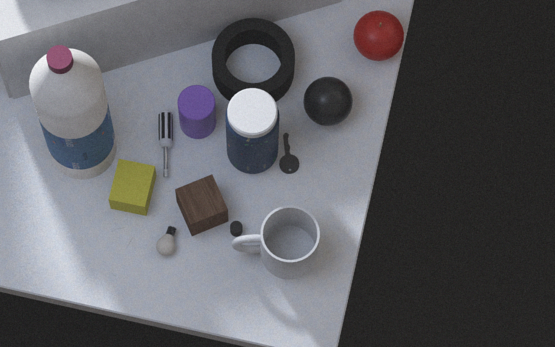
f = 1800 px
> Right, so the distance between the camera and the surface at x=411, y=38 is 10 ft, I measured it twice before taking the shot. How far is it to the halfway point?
5 ft
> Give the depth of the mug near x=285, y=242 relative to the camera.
7 ft
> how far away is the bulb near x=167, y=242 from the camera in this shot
7 ft
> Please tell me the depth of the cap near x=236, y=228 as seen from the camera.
7 ft
